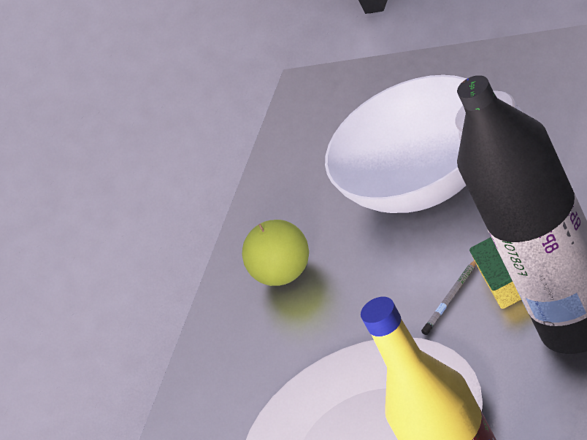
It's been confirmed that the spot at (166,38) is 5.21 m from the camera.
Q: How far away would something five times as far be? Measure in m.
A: 26.05 m
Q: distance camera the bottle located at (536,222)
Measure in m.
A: 2.77 m
